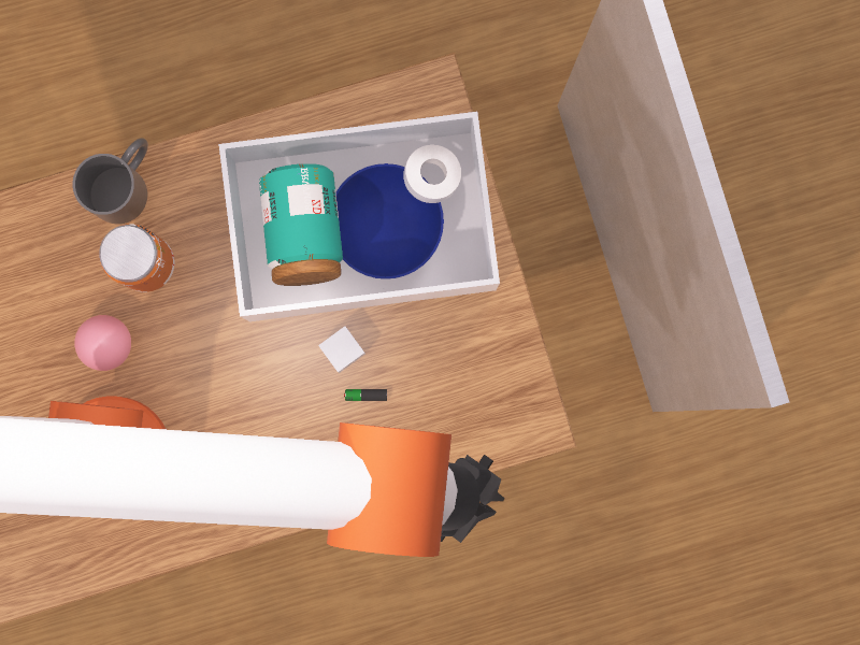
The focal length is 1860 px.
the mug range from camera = 2.25 meters
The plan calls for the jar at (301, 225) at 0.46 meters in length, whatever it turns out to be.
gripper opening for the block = 0.04 meters
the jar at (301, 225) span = 0.14 meters
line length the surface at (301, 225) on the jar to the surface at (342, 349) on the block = 0.17 meters
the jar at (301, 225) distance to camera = 2.13 meters
